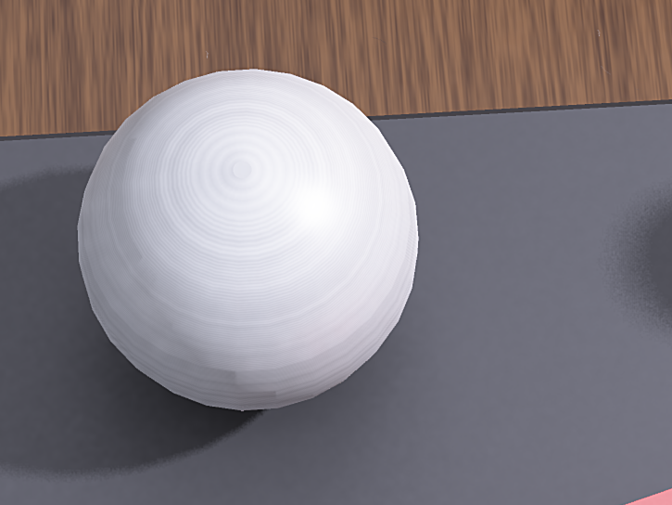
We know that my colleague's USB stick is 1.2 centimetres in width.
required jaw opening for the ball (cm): 6.5
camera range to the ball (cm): 49.2
